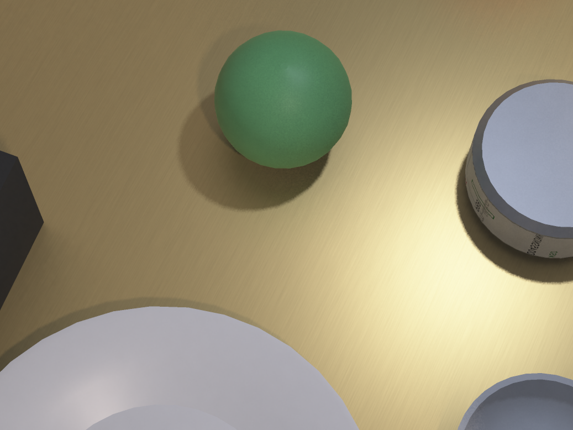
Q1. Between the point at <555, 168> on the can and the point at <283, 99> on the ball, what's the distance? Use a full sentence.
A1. A string stretched from the point at <555, 168> on the can to the point at <283, 99> on the ball would measure 13.5 cm.

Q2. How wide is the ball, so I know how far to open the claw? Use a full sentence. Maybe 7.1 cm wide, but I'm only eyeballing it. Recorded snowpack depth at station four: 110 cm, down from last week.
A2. The ball measures 6.5 cm across.

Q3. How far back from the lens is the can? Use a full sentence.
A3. The can has a depth from the camera of 64.7 cm.

